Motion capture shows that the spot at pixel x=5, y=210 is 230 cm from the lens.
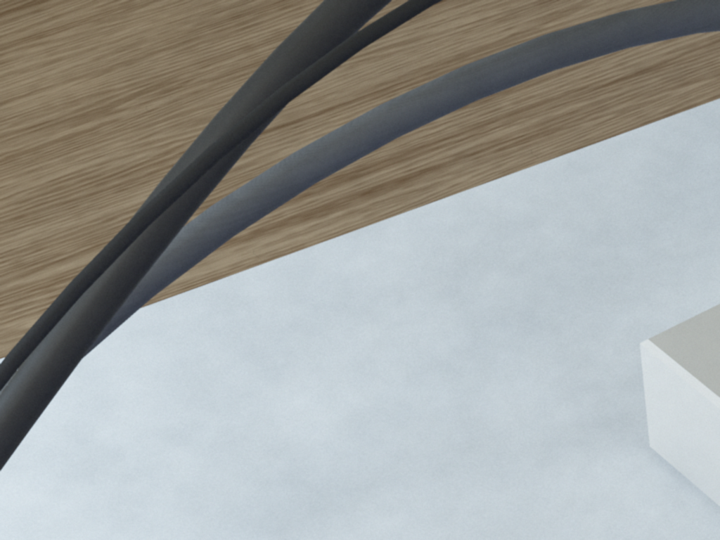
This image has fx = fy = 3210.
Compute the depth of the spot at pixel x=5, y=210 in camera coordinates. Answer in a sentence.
The camera depth at the spot at pixel x=5, y=210 is 230 cm.
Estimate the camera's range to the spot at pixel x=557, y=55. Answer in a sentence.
The distance from the camera to the spot at pixel x=557, y=55 is 81.7 cm.
